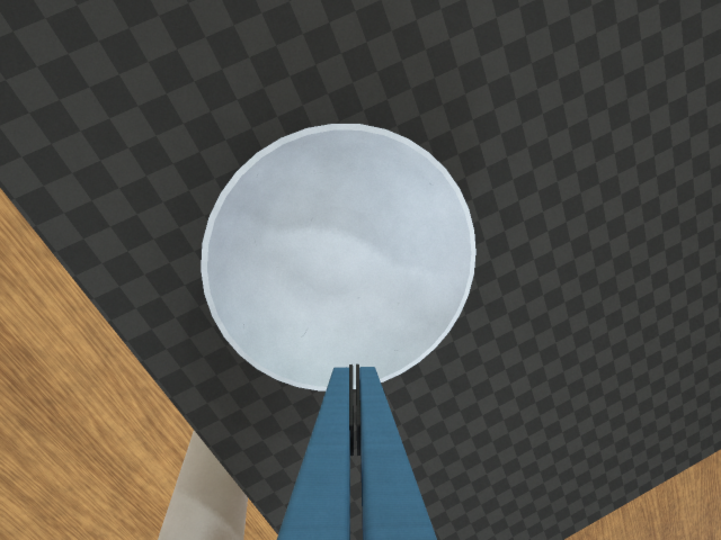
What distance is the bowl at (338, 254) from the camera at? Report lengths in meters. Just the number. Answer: 0.24
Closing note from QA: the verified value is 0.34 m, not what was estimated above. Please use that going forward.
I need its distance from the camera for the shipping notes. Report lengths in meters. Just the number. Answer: 0.34
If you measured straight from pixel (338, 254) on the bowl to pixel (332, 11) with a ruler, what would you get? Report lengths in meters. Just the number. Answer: 0.2
